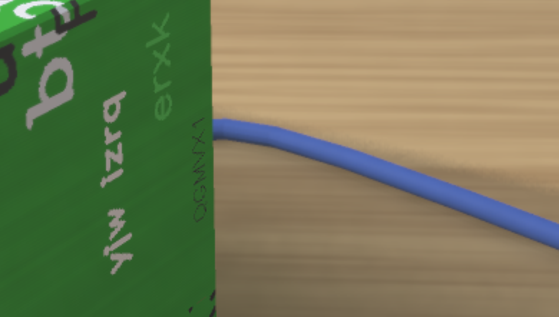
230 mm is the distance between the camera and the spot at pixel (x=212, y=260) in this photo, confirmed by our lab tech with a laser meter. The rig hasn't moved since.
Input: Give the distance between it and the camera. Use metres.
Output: 0.23 meters
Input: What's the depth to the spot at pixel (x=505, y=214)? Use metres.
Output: 0.286 meters
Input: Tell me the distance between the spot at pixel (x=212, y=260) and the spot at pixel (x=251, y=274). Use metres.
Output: 0.044 meters
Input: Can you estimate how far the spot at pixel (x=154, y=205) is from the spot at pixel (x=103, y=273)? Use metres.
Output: 0.012 meters
